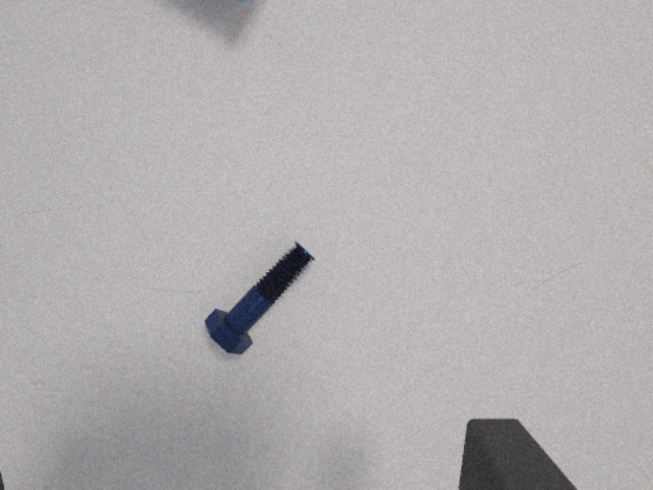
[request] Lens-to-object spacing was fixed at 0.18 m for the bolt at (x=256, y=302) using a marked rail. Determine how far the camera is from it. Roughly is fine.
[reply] 0.18 m
